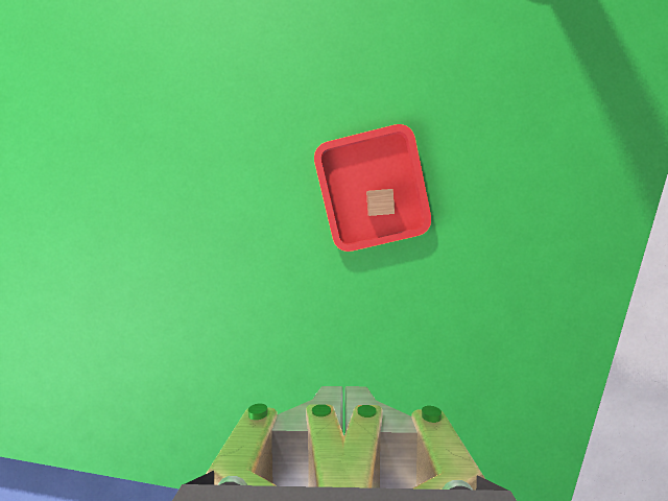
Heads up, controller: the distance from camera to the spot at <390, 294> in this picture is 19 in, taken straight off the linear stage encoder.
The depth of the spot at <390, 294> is 19 in.
